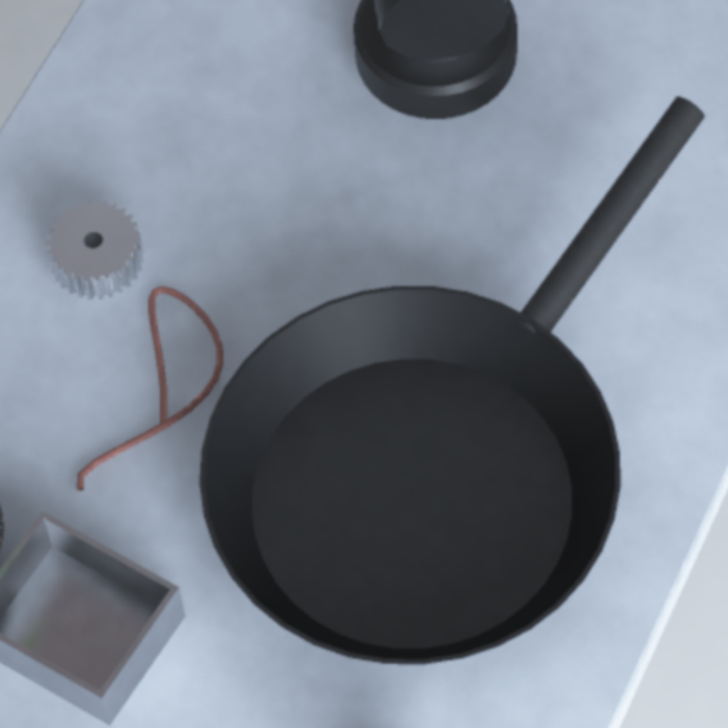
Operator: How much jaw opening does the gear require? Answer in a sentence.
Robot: That'd be about 6 centimetres.
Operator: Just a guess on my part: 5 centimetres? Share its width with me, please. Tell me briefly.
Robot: Approximately 6 centimetres.
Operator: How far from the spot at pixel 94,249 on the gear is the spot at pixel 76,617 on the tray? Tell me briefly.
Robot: Straight line: 23 centimetres.
